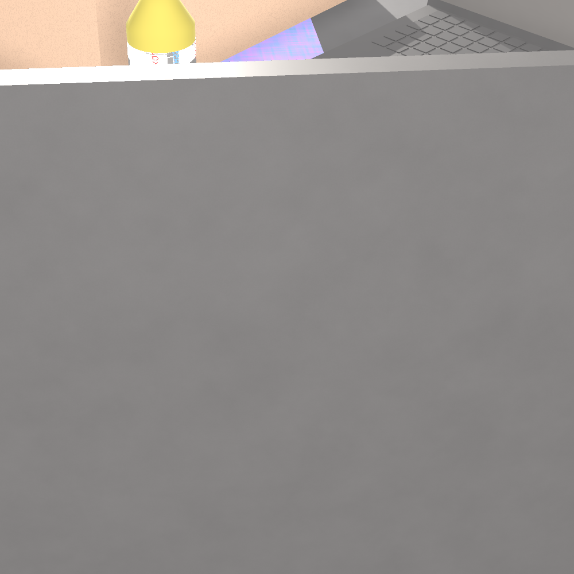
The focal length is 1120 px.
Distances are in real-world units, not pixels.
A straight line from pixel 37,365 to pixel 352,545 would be 31 cm long.
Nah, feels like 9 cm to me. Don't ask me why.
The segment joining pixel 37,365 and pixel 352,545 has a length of 31 cm.
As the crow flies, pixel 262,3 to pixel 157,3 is 22 cm.
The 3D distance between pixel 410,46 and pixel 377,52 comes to 4 cm.
